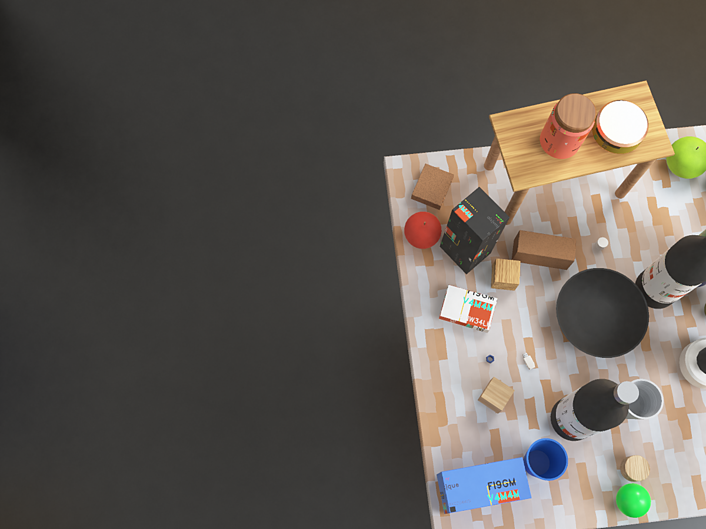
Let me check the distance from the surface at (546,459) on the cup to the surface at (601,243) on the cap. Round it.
roughly 0.4 m
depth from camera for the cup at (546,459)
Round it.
roughly 1.4 m
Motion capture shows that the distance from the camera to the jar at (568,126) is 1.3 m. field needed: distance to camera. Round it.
1.3 m
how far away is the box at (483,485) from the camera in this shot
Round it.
roughly 1.4 m
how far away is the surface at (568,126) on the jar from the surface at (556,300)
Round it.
roughly 0.4 m
